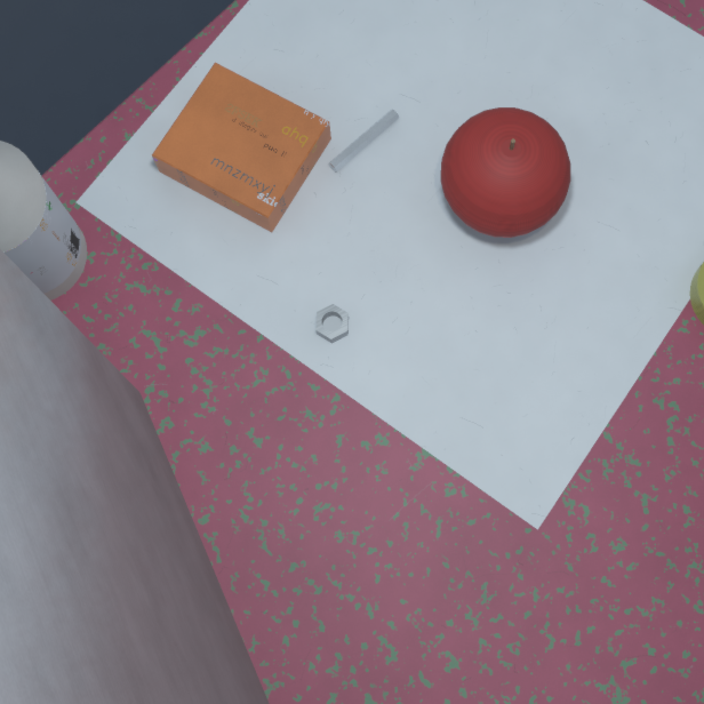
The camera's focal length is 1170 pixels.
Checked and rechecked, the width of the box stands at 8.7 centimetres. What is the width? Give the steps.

Physical size = 8.7 cm (as stated)
There's nothing to calculate: the width is 8.7 cm.
